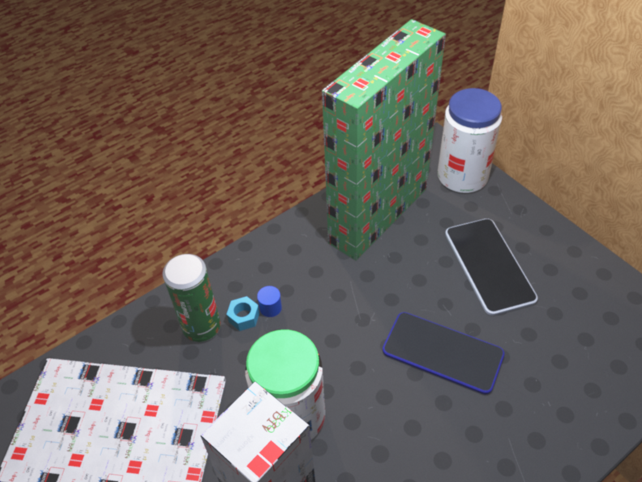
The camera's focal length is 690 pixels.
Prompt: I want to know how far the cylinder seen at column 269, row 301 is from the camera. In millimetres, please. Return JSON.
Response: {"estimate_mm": 942}

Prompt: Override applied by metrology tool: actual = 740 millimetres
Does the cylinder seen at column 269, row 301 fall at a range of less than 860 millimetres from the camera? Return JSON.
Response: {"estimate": true}

